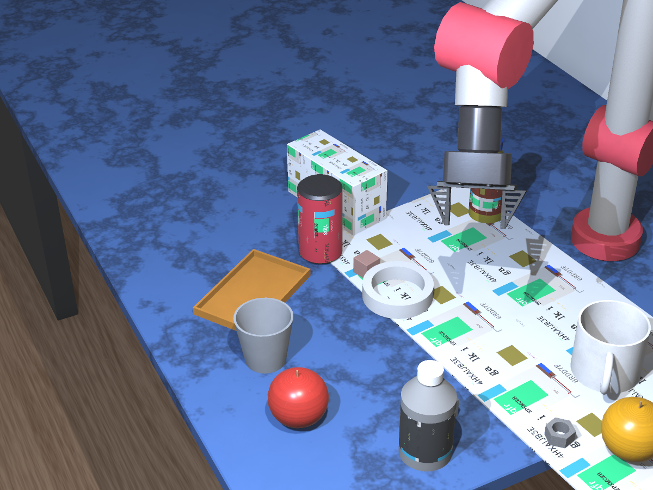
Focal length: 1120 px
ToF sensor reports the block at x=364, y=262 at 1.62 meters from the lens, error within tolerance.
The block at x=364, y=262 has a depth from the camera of 1.62 meters.
